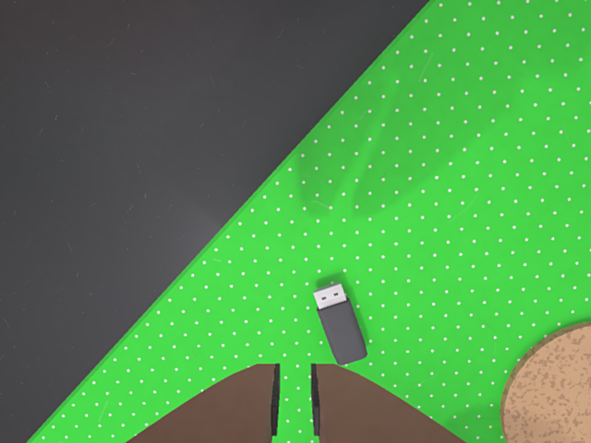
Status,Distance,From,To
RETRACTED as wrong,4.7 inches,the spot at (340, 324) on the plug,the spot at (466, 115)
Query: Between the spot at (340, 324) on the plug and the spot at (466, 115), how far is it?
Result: Around 4.5 inches
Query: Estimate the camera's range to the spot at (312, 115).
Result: Around 33.8 inches
